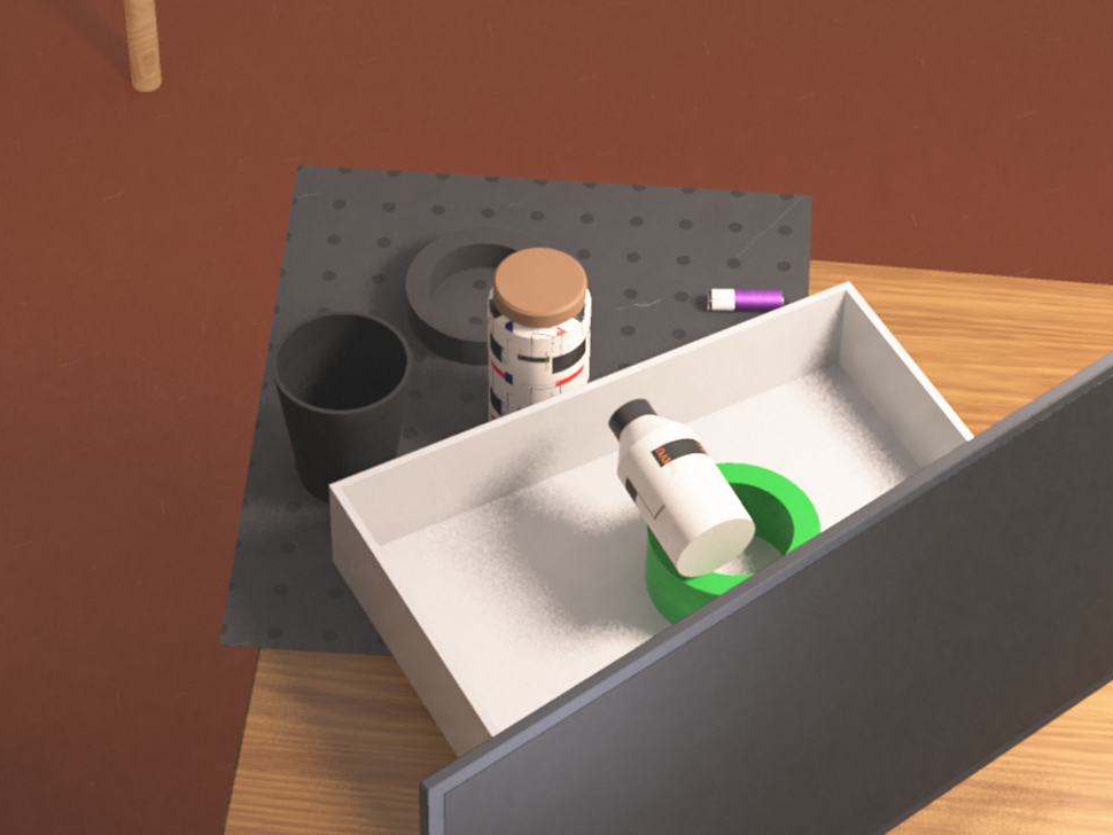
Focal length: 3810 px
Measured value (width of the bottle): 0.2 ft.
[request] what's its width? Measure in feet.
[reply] 0.2 ft
